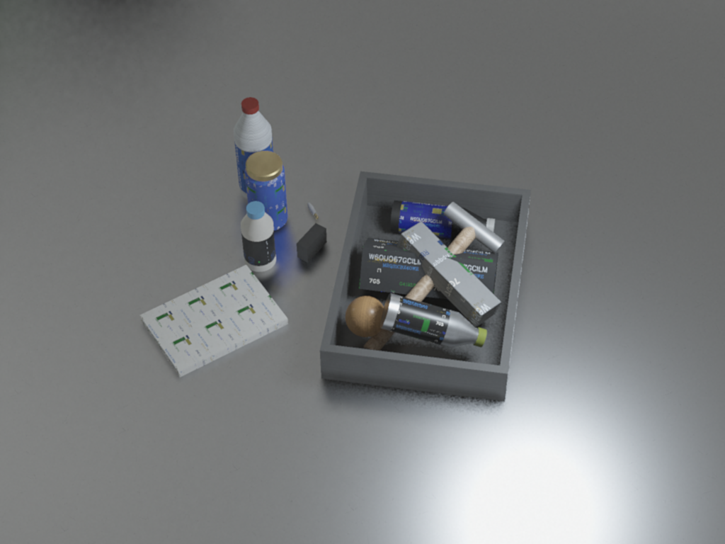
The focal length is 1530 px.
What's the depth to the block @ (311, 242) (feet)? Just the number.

8.6

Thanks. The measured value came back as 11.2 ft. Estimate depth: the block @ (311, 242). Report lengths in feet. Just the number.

11.2

